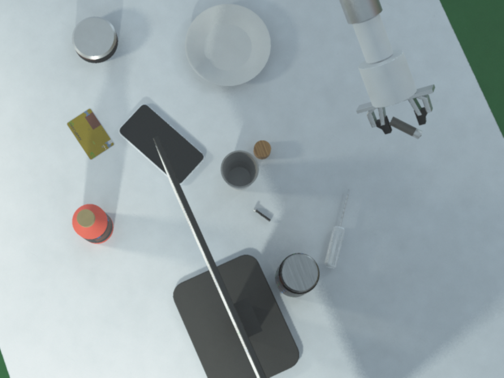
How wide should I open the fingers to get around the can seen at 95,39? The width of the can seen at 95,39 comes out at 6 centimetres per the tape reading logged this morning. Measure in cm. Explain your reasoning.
True size ≈ 6.0 cm (given)
No estimate is needed, so the answer is 6.0 cm.
